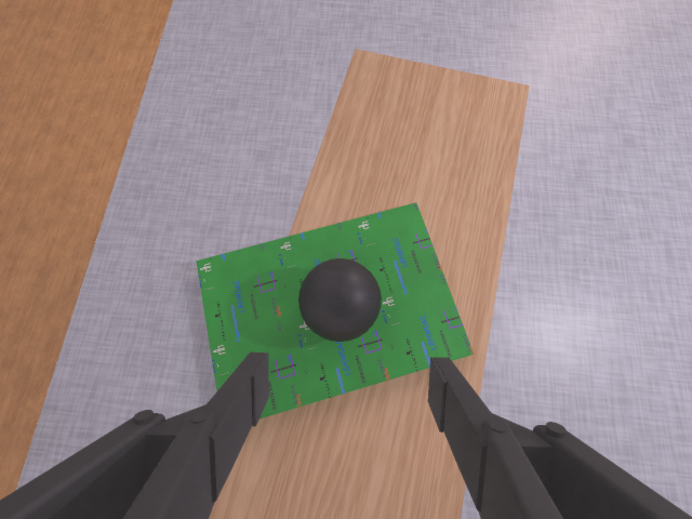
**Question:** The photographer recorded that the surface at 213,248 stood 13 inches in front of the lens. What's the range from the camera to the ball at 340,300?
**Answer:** 9.2 inches

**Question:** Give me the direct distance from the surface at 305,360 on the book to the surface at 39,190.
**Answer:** 58.5 inches

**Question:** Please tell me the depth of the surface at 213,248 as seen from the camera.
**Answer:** 13 inches

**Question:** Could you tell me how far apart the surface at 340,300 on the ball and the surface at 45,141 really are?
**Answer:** 64.7 inches

